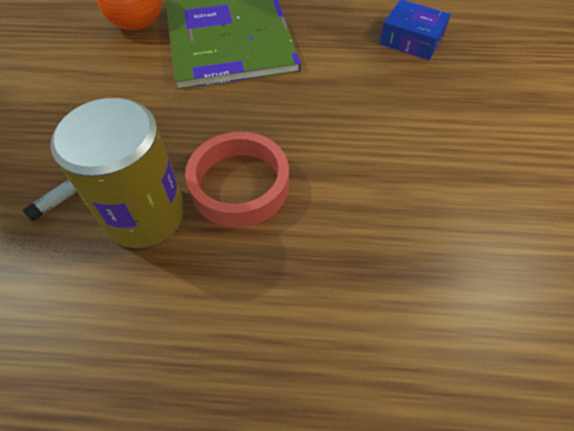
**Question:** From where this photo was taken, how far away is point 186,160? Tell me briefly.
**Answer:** About 436 mm.

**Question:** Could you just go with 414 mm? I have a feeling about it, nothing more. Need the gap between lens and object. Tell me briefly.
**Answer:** Close to 436 mm.

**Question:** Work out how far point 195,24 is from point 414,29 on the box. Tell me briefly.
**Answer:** 266 mm or so.

